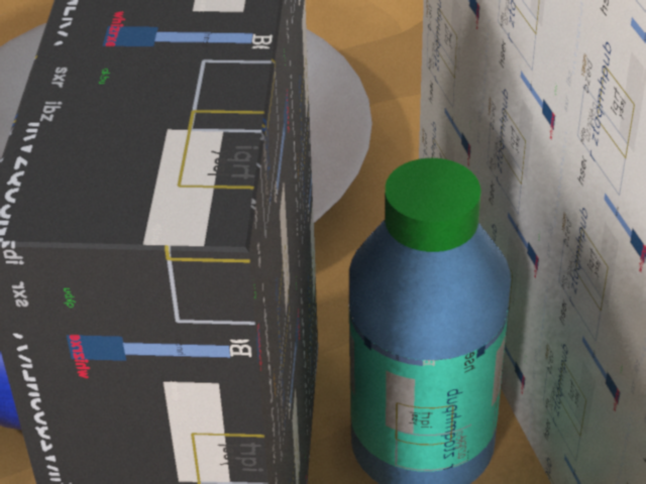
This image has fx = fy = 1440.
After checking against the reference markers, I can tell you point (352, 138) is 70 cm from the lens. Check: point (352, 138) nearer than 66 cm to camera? no
